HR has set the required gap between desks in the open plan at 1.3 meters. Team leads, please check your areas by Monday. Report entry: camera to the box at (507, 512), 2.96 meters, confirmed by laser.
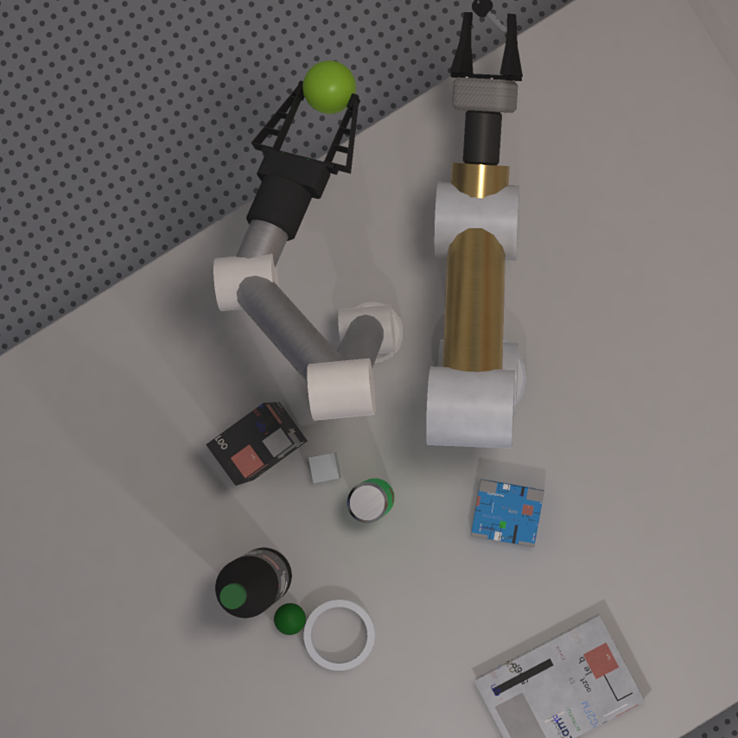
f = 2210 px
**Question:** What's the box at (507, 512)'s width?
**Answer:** 0.08 meters wide.

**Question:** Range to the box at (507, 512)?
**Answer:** 2.96 meters from the camera.

